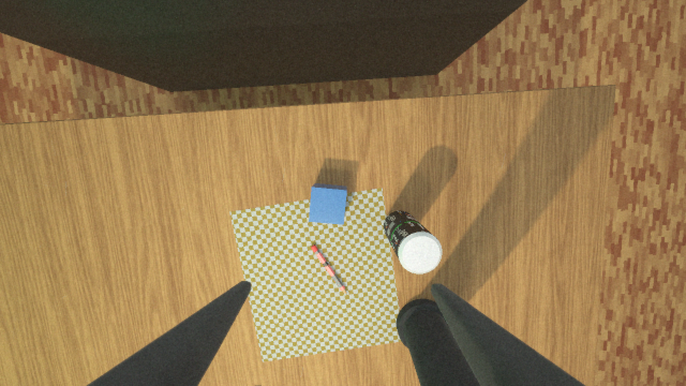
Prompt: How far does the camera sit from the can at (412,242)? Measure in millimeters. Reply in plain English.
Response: The can at (412,242) is at a depth of 337 mm.

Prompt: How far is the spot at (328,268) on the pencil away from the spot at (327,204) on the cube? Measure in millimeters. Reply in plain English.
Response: A straight line from the spot at (328,268) on the pencil to the spot at (327,204) on the cube would be 125 mm long.

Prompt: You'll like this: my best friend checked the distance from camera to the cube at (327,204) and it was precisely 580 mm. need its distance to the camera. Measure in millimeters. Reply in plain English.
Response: Seen from the camera, the cube at (327,204) lies at a depth of 580 mm.

